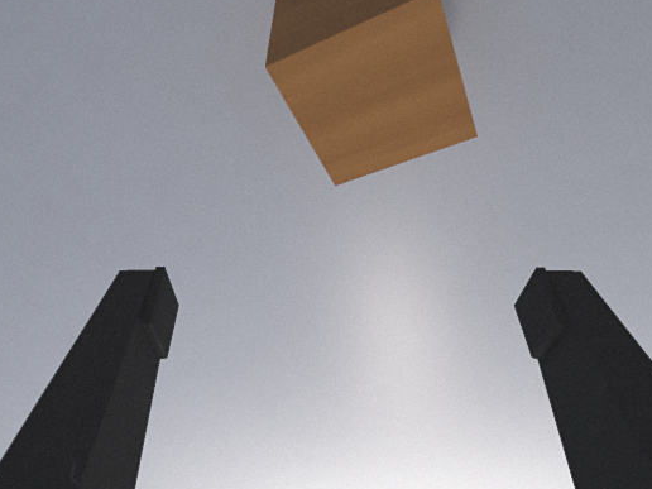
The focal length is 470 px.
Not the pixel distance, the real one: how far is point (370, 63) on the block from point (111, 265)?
about 149 millimetres

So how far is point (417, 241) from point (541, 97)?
about 69 millimetres

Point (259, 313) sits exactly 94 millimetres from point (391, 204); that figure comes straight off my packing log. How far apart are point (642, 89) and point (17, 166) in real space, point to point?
about 206 millimetres

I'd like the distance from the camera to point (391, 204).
about 178 millimetres

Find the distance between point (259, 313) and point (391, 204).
94 millimetres

